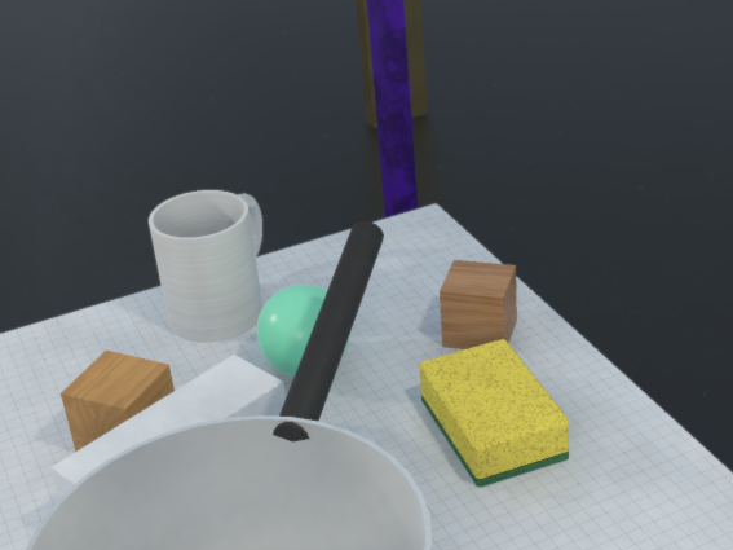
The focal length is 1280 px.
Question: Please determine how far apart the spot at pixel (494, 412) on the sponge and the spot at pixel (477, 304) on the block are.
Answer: It's about 11 cm.

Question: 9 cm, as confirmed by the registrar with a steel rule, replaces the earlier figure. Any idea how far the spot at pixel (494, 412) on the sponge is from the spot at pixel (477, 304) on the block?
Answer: I get 9 cm.

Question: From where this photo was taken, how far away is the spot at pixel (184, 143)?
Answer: The camera is 237 cm from the spot at pixel (184, 143).

